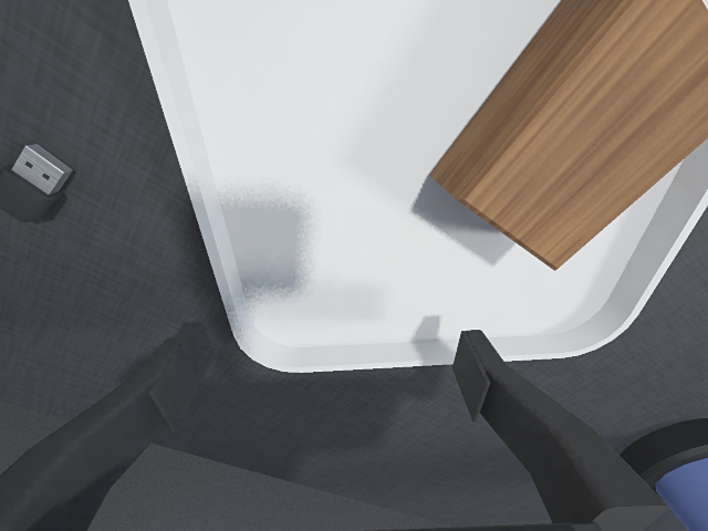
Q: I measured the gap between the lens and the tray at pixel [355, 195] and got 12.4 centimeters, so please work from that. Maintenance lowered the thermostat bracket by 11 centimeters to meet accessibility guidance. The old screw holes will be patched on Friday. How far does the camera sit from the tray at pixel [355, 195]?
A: 12.4 centimeters
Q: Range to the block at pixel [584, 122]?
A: 8.1 centimeters
